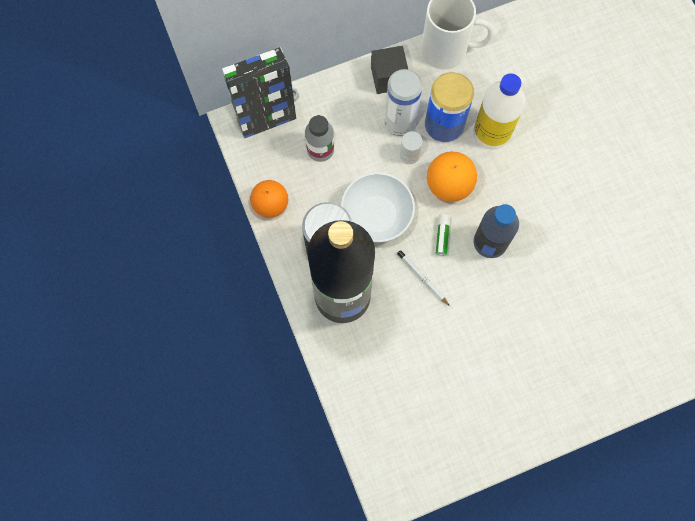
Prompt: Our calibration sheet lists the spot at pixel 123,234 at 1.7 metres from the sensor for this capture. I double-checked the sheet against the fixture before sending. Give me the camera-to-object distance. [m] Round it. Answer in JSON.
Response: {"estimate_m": 1.7}

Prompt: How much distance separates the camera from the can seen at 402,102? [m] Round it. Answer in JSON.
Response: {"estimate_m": 1.1}

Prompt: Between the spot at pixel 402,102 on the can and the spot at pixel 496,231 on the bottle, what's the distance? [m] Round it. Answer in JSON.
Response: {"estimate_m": 0.2}

